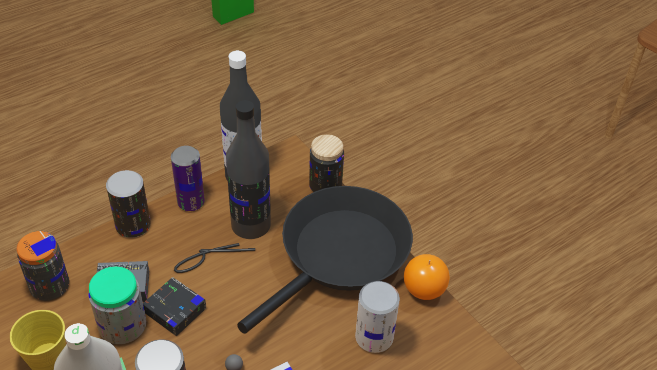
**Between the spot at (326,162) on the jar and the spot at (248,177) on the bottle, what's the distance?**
191 millimetres.

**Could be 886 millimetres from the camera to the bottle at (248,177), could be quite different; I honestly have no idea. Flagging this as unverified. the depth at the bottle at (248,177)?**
1513 millimetres.

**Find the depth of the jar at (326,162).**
1645 millimetres.

